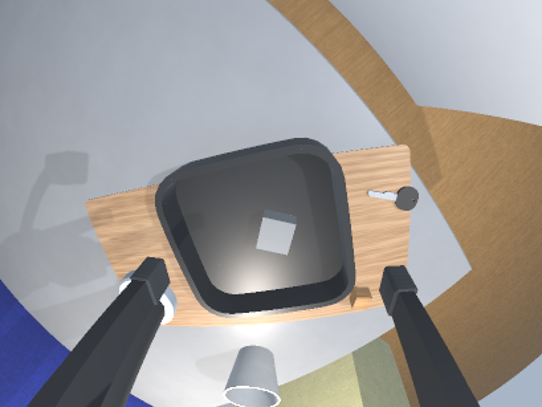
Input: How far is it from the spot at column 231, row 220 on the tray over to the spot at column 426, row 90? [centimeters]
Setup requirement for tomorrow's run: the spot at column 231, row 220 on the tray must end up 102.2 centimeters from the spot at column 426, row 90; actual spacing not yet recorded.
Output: approximately 83.6 centimeters
